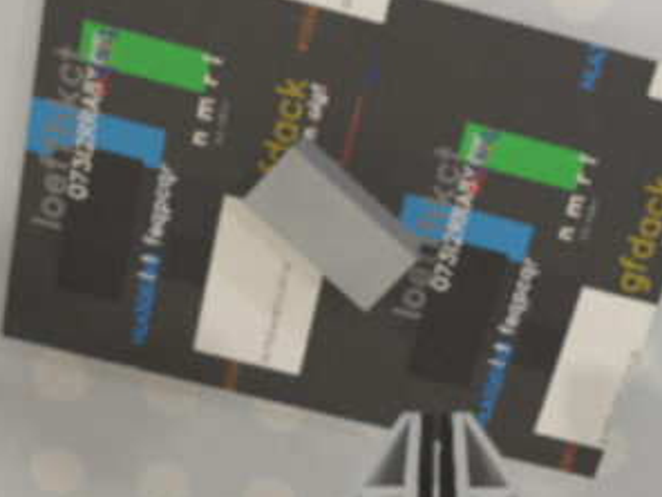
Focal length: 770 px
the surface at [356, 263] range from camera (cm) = 23.2
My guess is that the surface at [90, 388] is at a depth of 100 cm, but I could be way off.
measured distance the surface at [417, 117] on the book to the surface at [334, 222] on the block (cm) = 4.2
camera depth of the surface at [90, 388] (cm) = 29.3
